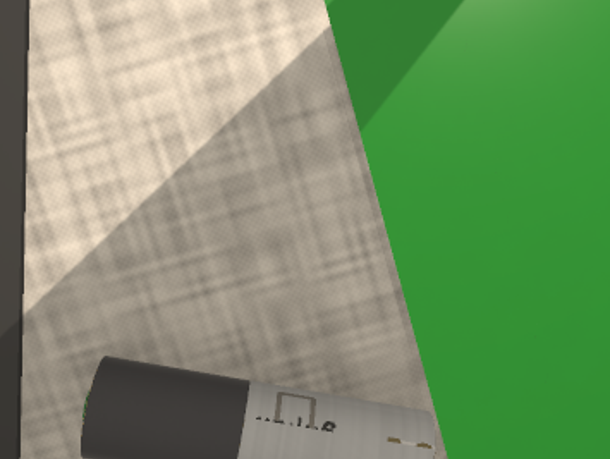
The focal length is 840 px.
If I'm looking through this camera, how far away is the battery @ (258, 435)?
Roughly 16.6cm from the viewpoint.
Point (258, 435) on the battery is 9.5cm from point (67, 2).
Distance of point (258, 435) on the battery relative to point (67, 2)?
I get 9.5cm.
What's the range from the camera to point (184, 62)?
That's 17.2cm.
